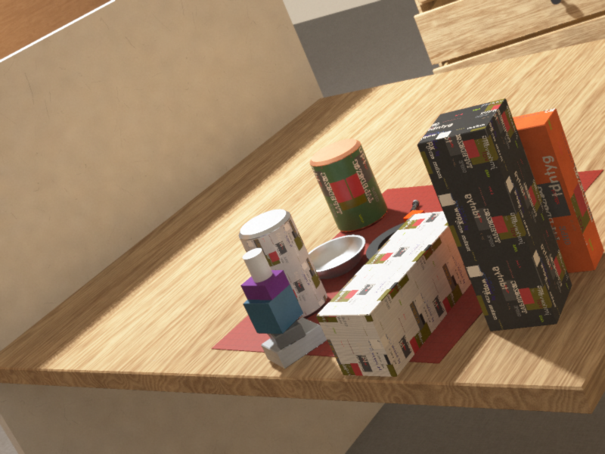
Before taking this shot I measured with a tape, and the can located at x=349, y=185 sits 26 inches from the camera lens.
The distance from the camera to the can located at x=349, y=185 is 26 inches.
